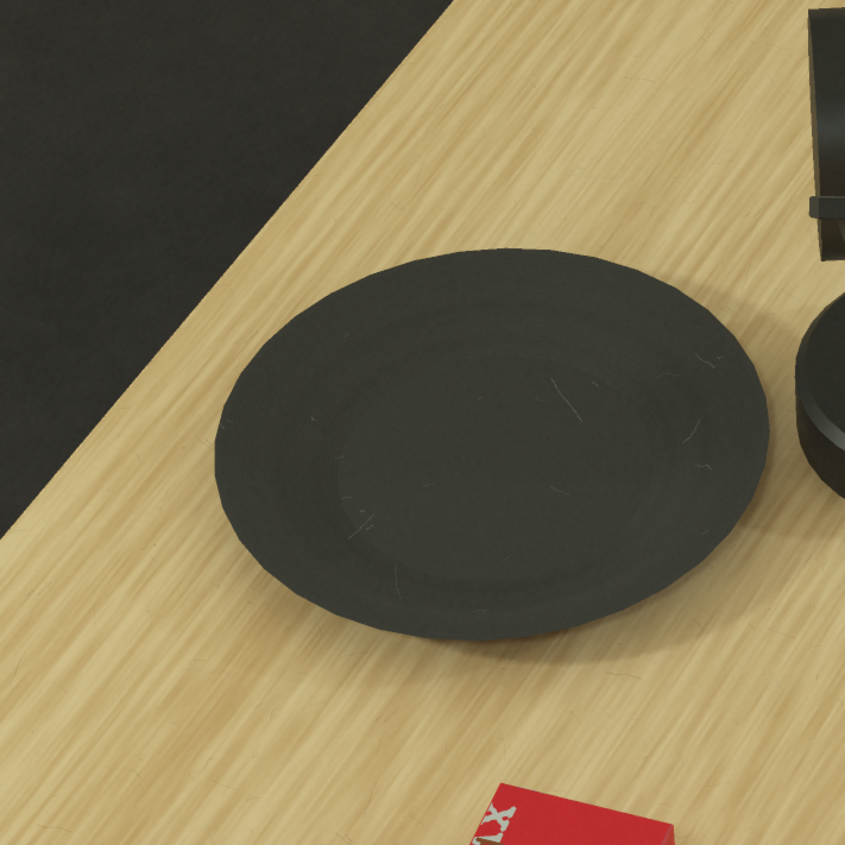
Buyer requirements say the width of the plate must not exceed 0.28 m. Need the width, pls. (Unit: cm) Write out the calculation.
Distance from the camera: about 173.4 cm
Edges: (215, 465), (768, 423)
Apparent size = sqrt((768 - 215)^2 + (465 - 423)^2) = 555 px
Focal length: about 4450 px
Real size = distance from the camera * apparent size / focal length = 173.4 * 555 / 4450 = 21.6 cm
